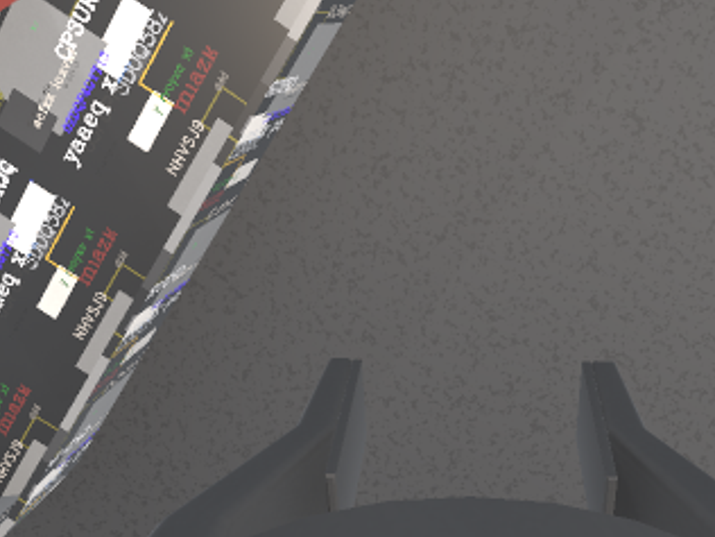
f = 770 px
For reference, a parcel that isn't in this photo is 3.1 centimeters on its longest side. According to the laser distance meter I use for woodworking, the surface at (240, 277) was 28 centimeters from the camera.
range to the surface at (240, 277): 28 centimeters
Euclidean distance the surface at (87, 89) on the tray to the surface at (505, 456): 19.1 centimeters
